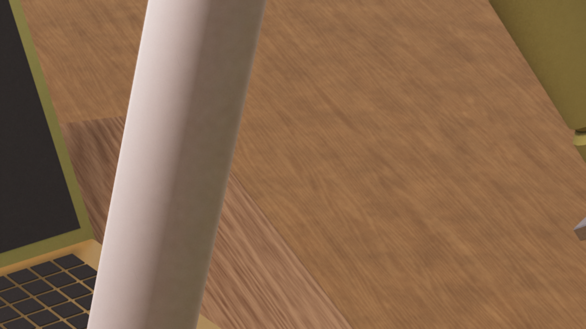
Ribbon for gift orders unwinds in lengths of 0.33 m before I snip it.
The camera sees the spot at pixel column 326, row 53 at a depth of 3.73 m.
